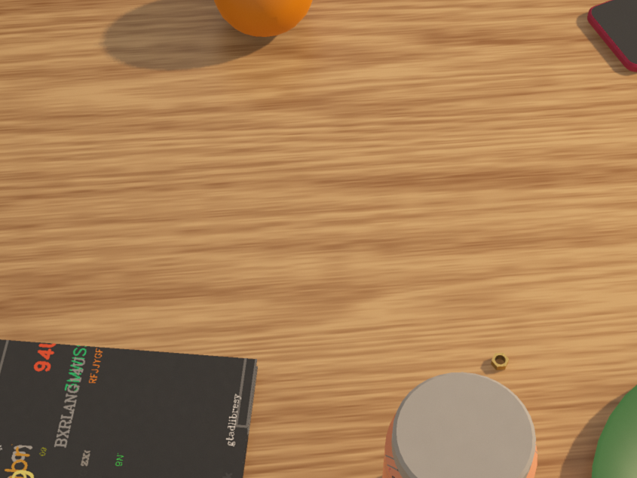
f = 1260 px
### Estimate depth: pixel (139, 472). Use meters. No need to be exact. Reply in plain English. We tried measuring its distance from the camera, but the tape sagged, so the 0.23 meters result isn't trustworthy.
The camera sees pixel (139, 472) at a depth of 0.75 meters.

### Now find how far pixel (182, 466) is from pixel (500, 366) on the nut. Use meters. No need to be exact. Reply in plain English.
From pixel (500, 366) on the nut to pixel (182, 466) it is 0.21 meters.

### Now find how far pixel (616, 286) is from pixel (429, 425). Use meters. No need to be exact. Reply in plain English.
As the crow flies, pixel (429, 425) to pixel (616, 286) is 0.24 meters.

